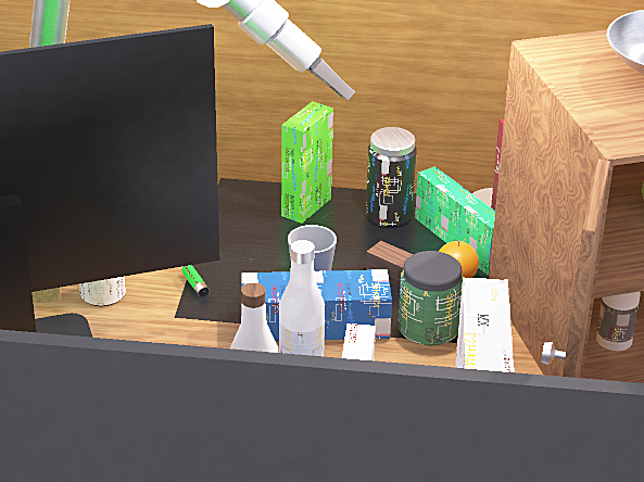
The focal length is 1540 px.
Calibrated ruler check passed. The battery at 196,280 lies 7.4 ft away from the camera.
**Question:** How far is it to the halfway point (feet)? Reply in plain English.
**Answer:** It works out to 3.7 ft.

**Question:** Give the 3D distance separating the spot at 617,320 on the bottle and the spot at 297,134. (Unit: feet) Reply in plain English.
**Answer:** 1.8 ft

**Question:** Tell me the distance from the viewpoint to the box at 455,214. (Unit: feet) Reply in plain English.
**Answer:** The camera is 7.6 ft from the box at 455,214.

